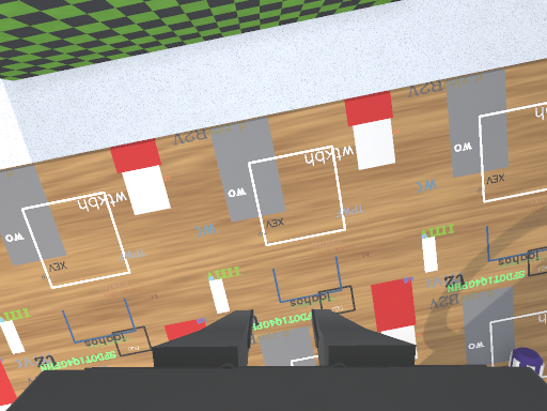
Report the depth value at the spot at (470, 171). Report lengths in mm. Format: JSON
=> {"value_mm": 252}
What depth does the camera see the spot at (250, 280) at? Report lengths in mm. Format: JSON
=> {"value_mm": 266}
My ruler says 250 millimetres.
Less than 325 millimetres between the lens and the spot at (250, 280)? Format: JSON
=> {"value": true}
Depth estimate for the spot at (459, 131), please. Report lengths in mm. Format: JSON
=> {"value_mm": 230}
